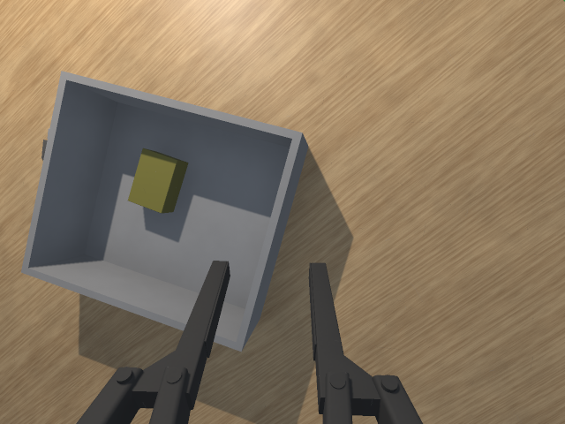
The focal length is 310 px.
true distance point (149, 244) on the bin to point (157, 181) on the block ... 7.5 centimetres
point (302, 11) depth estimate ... 30.3 centimetres
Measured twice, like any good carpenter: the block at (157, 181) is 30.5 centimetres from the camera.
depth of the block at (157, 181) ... 30.5 centimetres
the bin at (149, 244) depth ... 33.7 centimetres
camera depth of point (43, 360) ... 36.9 centimetres
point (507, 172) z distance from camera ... 28.3 centimetres
